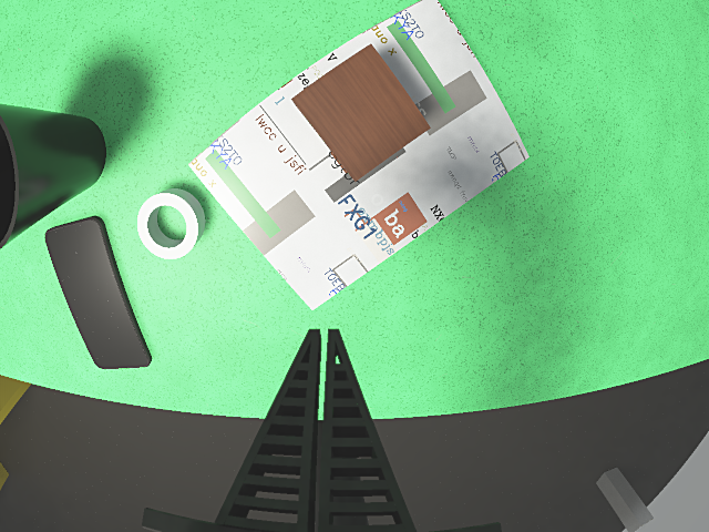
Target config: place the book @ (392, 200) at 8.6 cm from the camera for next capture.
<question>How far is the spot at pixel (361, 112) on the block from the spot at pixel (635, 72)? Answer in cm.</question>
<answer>30.4</answer>
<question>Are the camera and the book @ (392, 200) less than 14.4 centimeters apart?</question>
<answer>No</answer>
